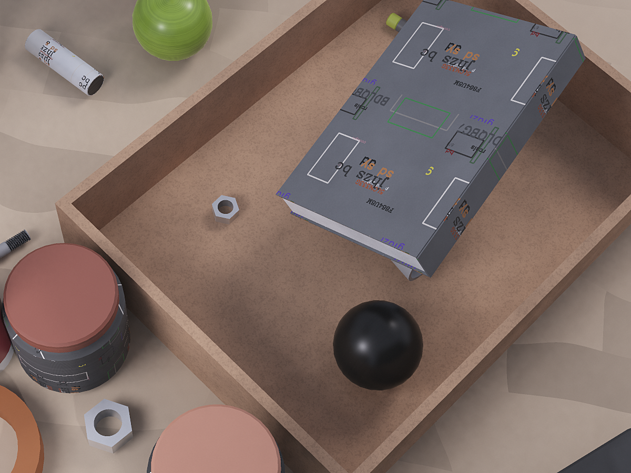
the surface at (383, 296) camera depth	99 cm
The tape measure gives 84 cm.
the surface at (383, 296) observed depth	84 cm
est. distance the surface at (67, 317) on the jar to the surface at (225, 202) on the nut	16 cm
